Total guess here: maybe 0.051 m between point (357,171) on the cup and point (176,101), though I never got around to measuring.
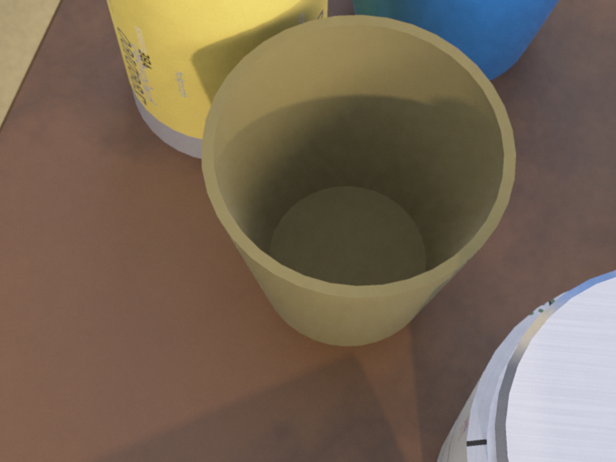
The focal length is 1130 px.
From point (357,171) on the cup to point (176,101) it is 0.061 m.
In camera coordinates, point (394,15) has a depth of 0.343 m.
